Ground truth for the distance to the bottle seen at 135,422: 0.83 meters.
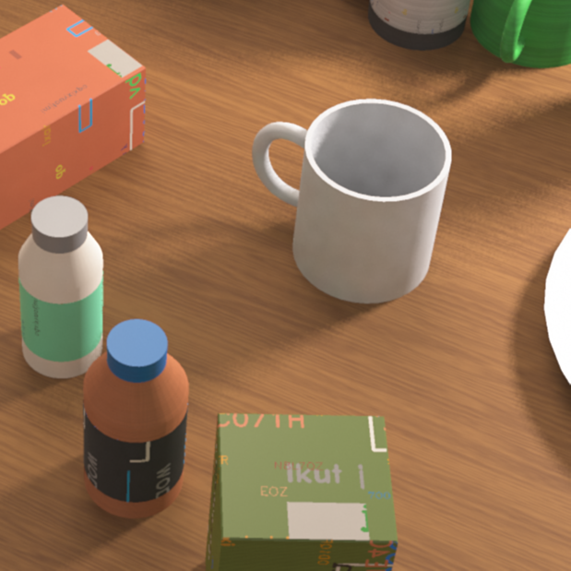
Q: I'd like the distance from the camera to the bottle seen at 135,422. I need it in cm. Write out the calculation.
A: Distance = 83.0 cm (given)
There's nothing to calculate: the depth is 83.0 cm.
